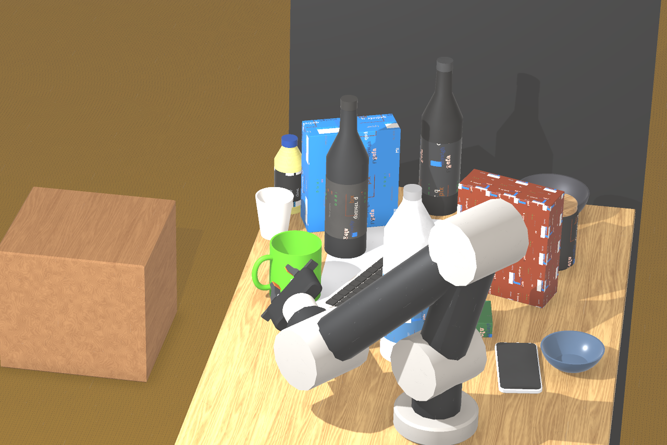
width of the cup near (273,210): 0.06 metres
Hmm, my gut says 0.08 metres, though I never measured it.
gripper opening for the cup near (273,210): 0.06 metres
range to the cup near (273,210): 4.36 metres
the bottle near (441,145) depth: 4.42 metres
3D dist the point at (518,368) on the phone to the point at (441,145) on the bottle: 0.57 metres
